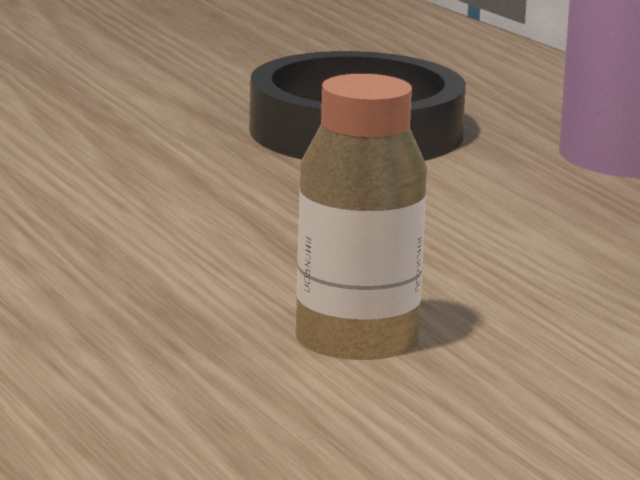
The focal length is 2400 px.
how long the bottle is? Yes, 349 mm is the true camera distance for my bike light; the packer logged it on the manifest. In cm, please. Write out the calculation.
Distance ≈ 81.5 cm
Opposite edges: (356, 359), (367, 74)
Apparent size = sqrt((367 - 356)^2 + (359 - 74)^2) = 285 px
True size = distance * apparent size / focal length = 81.5 * 285 / 2400 = 9.7 cm
